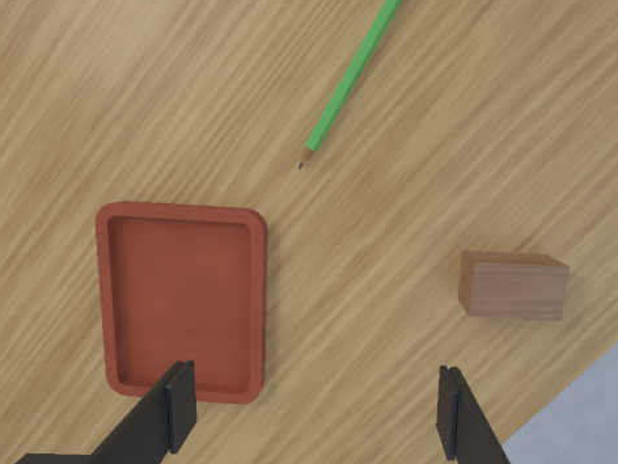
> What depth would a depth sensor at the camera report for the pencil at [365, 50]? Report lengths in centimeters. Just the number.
23
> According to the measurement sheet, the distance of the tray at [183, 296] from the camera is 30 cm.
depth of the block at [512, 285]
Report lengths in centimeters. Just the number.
24
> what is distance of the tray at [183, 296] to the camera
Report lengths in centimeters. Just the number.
30
